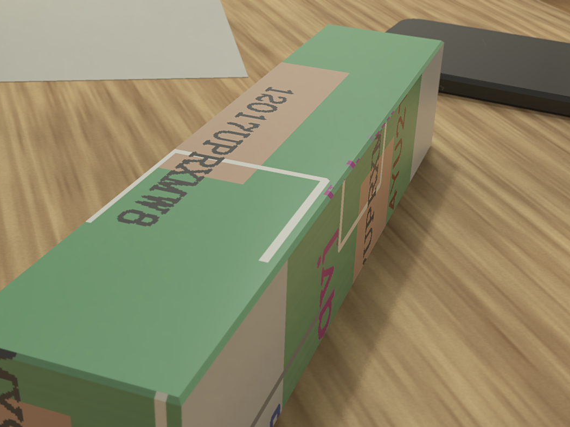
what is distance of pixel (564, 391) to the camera ~0.184m
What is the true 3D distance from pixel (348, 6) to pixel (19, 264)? ~0.286m
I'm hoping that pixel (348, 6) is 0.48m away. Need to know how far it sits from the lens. ~0.458m
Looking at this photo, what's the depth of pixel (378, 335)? ~0.2m
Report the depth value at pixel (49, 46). ~0.378m
